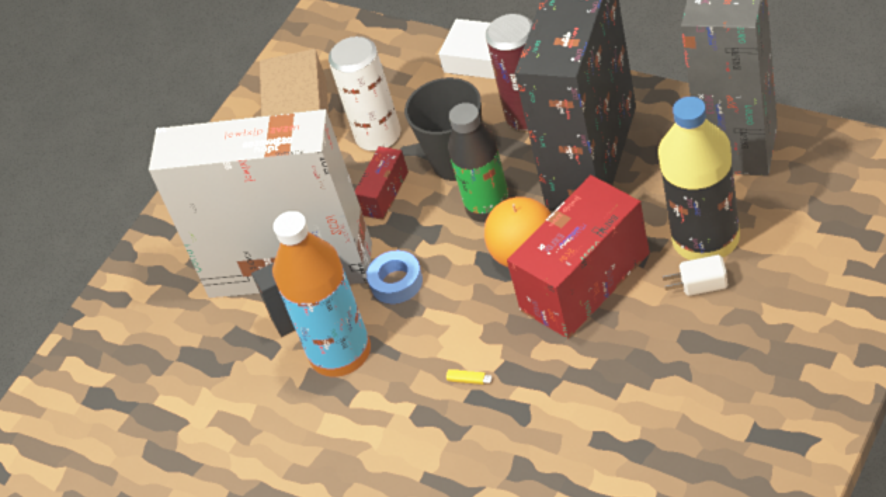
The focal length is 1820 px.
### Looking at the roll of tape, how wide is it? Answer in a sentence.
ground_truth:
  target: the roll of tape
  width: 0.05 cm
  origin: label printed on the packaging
0.05 cm can't be right. It looks like about 0.05 metres.

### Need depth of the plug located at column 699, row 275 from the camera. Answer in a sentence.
The camera is 1.8 metres from the plug located at column 699, row 275.

